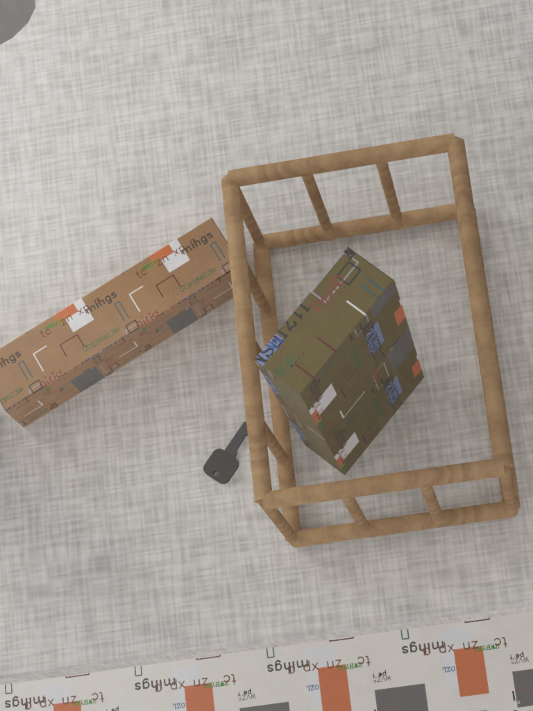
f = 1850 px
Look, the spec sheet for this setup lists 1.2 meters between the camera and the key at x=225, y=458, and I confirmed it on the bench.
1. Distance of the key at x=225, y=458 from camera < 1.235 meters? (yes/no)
yes
